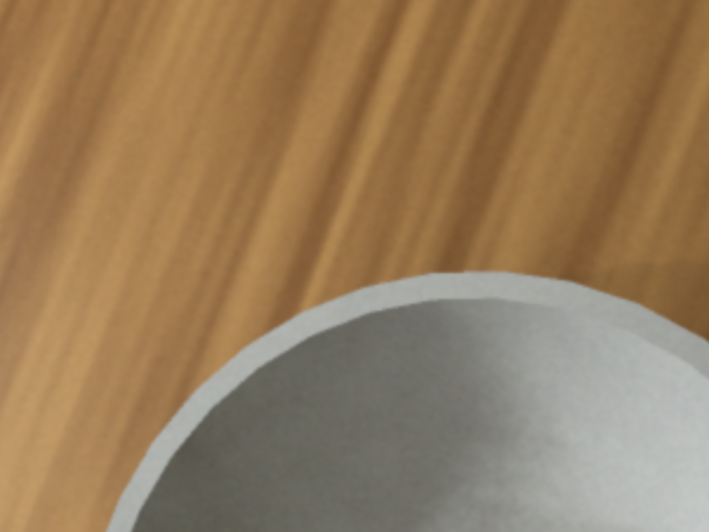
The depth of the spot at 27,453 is 18 cm.
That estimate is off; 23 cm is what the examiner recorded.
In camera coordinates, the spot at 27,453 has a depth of 23 cm.
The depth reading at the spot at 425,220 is 21.6 cm.
